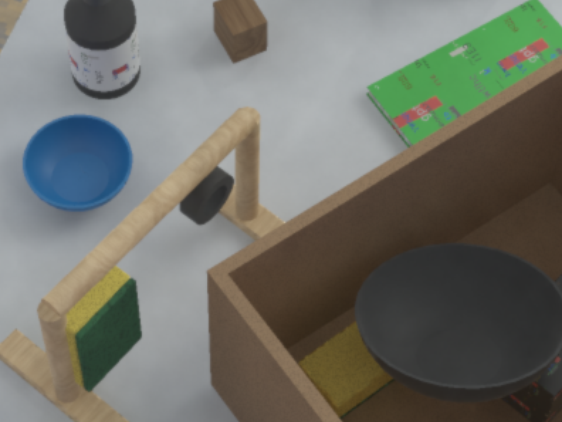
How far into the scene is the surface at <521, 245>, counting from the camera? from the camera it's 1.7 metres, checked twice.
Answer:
1.7 metres
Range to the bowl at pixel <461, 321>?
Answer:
roughly 1.58 metres
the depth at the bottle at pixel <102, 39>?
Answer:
roughly 1.69 metres
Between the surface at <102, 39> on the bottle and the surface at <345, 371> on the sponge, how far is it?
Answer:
roughly 0.39 metres
